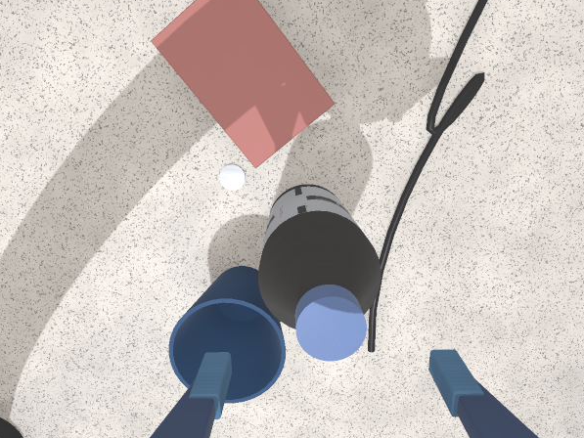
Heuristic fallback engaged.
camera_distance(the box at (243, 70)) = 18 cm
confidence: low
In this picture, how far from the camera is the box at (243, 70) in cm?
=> 27.1
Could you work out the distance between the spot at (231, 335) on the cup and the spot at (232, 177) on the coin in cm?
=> 14
